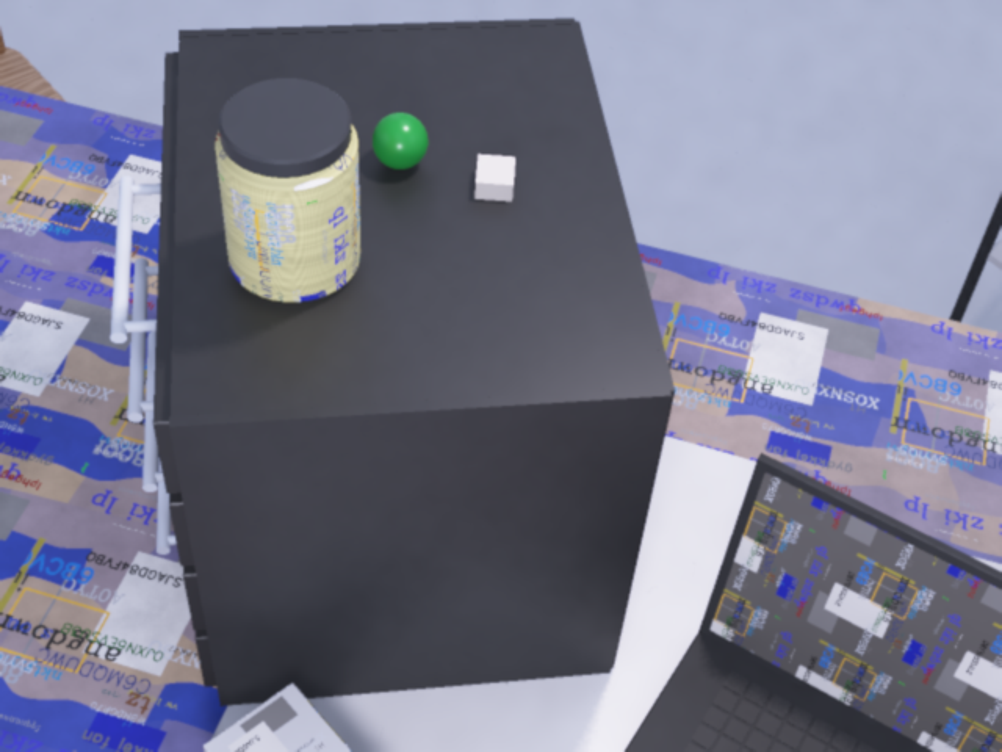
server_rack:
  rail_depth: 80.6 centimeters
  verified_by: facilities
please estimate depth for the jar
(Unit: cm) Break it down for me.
True size ~ 8.5 cm
Opposite edges: (221, 192), (357, 188)
Size in the image = sqrt((357 - 221)**2 + (192 - 188)**2) = 136 px
Focal length ~ 1500 px
Depth = focal length * true size / size in the image = 1500 * 8.5 / 136 = 93.8 cm
